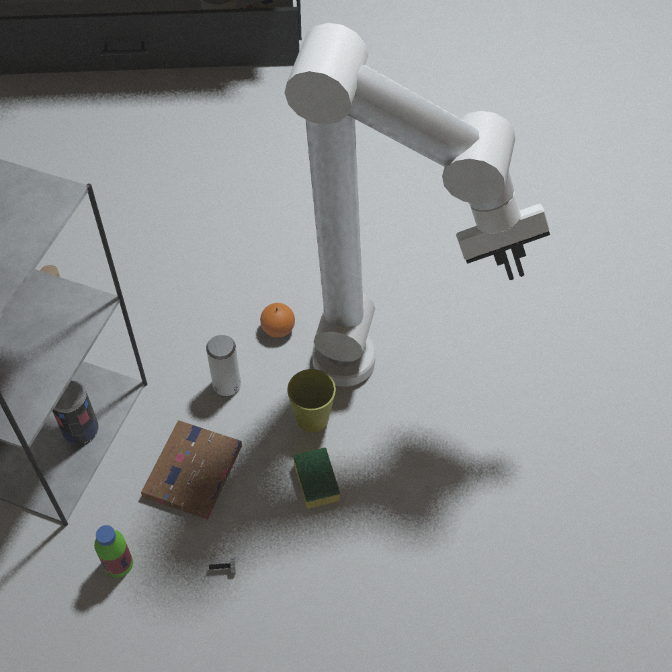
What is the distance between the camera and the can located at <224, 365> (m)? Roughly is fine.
~1.8 m.

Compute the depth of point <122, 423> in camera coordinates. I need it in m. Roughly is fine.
~1.9 m.

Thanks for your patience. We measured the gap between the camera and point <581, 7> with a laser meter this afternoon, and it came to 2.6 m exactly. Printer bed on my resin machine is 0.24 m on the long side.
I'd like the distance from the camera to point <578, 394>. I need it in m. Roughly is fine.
~2 m.

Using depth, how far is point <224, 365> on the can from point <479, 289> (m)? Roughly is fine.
~0.6 m.

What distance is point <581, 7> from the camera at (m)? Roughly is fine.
2.6 m.

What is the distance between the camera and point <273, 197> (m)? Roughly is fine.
~2.2 m.

